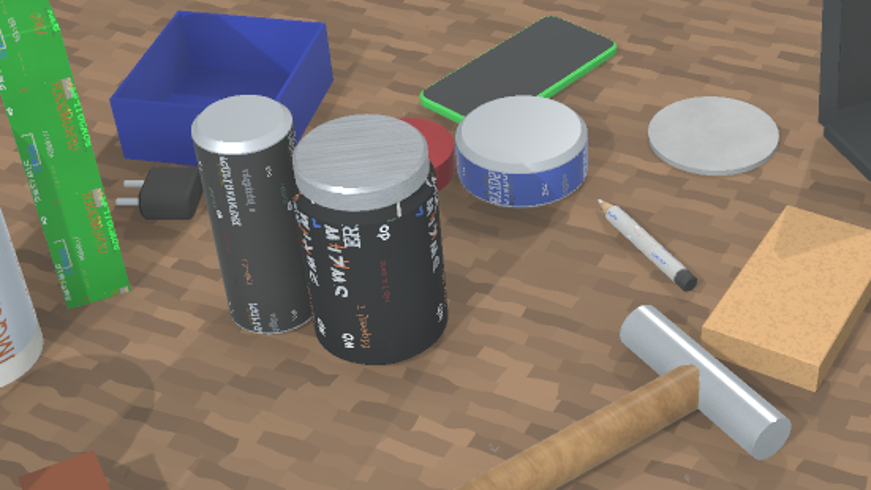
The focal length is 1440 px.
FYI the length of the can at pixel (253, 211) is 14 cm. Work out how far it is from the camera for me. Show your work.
Actual span ≈ 14.0 cm (given)
Opposite edges: (236, 97), (283, 333)
Span in pixels = sqrt((283 - 236)^2 + (333 - 97)^2) = 241 px
Depth = focal length * actual span / span in pixels = 1440 * 14.0 / 241 = 83.7 cm
